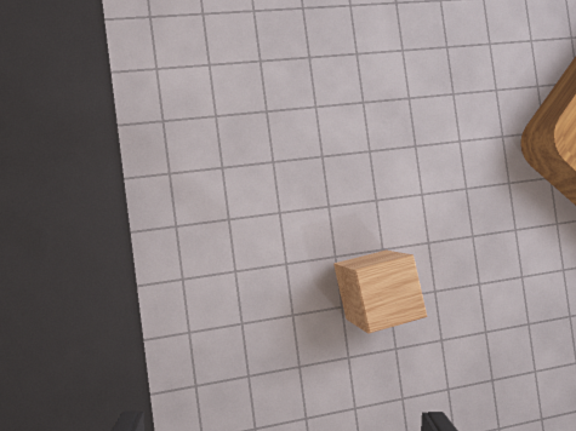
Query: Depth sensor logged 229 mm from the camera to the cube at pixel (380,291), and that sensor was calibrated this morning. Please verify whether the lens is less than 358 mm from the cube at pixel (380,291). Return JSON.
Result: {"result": true}
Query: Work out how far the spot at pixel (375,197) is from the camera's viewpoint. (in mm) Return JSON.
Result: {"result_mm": 264}
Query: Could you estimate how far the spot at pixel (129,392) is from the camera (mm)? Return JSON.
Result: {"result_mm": 233}
